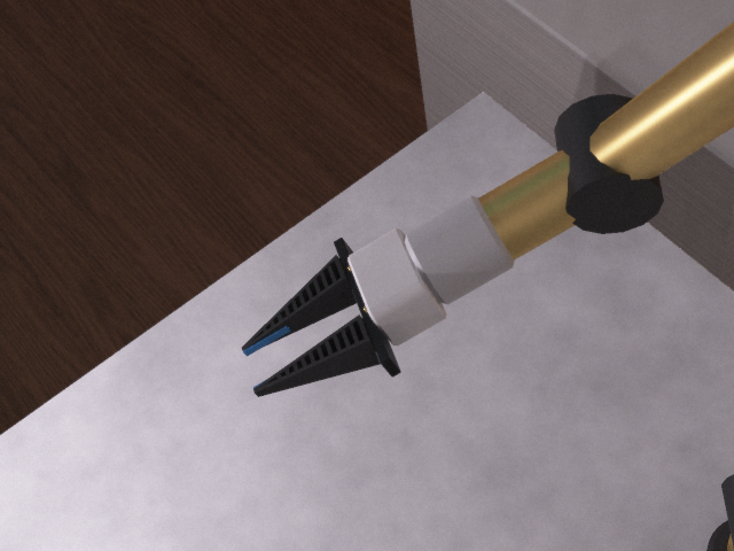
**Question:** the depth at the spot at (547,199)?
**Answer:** 696 millimetres

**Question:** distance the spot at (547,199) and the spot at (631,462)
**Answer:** 457 millimetres

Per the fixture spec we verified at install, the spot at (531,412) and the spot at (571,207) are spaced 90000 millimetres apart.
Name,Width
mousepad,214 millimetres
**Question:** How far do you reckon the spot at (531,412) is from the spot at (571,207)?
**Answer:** I think there's been a mix-up: it looks like 460 millimetres, not 90000 millimetres.

